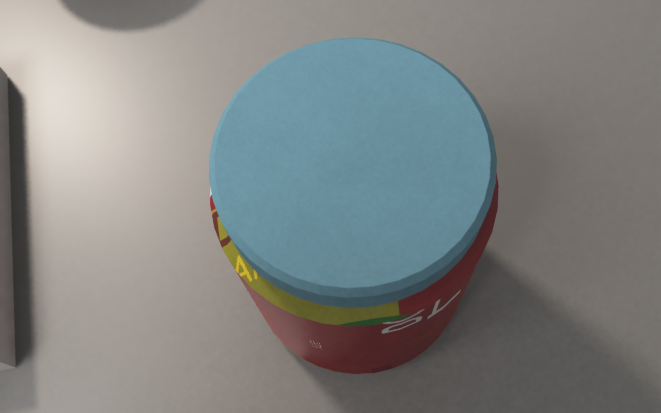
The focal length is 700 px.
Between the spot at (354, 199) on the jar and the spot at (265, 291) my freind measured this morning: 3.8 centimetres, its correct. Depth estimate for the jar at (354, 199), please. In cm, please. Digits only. 19
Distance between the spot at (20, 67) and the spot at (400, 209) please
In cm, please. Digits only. 24.7
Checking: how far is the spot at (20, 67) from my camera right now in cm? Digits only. 34.9
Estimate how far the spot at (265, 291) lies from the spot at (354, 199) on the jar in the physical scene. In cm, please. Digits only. 3.8
